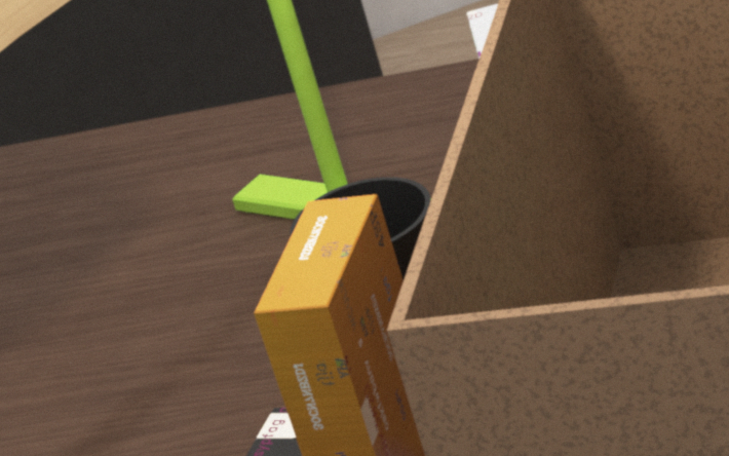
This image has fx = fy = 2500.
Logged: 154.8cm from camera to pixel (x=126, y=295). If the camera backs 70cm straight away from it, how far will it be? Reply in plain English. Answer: That would be 224.8cm.
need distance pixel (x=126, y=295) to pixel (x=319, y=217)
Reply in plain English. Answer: It comes to 35.1cm.
